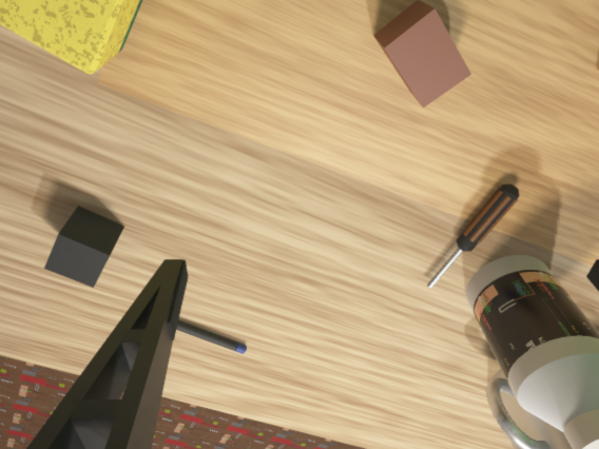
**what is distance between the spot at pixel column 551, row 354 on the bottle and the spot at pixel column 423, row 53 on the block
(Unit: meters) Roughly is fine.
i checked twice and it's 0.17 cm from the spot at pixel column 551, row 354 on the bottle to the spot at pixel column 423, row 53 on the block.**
I think there's been a mix-up: it looks like 0.17 meters, not 0.17 cm.

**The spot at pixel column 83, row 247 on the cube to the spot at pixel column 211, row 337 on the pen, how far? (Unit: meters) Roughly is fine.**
~0.12 meters

